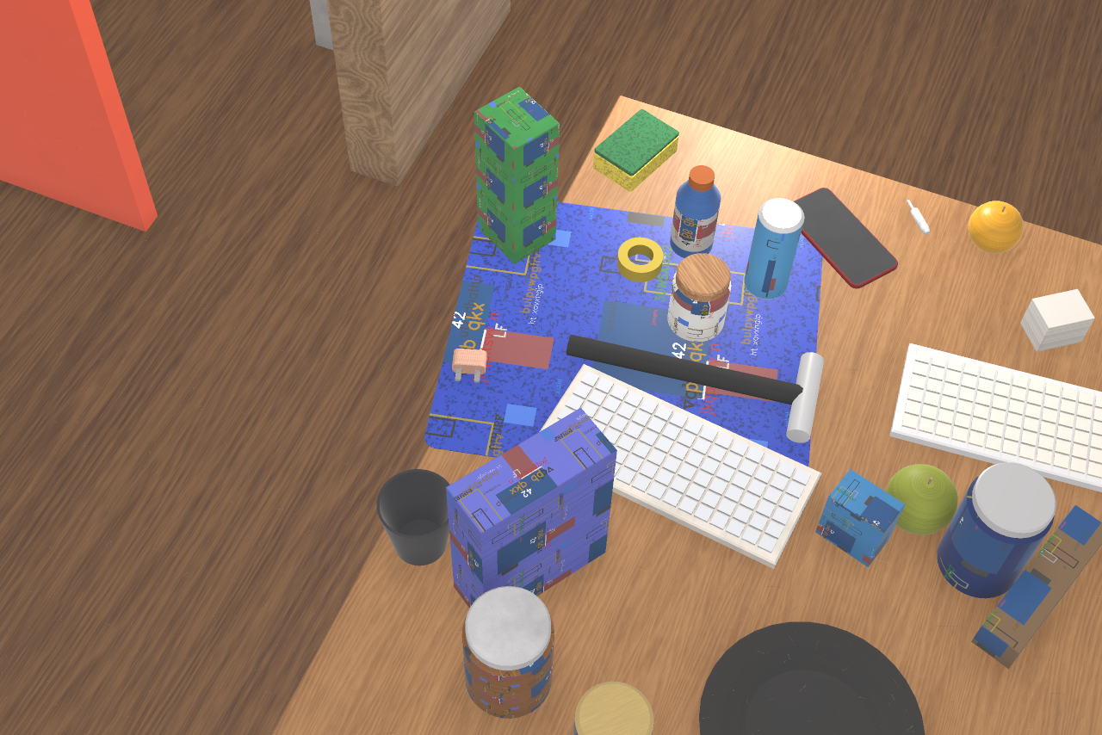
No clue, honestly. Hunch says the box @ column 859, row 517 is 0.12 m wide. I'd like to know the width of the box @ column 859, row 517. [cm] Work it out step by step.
Distance from the camera: about 149.5 cm
Edge pixels: (828, 497), (889, 537)
Apparent span = sqrt((889 - 828)^2 + (537 - 497)^2) = 73 px
Focal length: about 1430 px
Real span = distance from the camera * apparent span / focal length = 149.5 * 73 / 1430 = 7.6 cm
